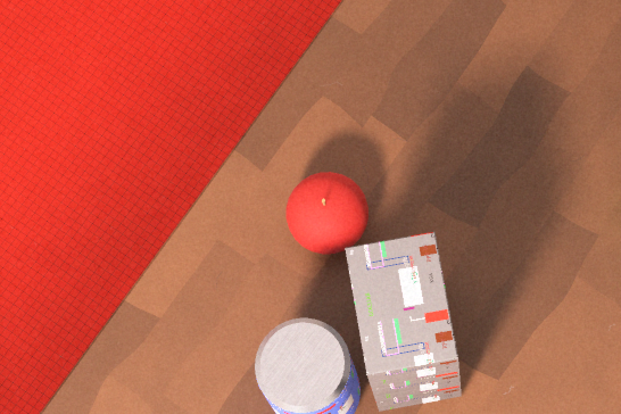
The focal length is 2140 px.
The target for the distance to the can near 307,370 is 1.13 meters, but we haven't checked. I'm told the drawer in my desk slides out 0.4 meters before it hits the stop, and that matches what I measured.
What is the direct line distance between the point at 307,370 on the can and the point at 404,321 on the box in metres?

About 0.08 meters

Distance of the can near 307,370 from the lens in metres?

About 1.47 meters

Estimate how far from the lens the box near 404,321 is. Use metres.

About 1.44 meters

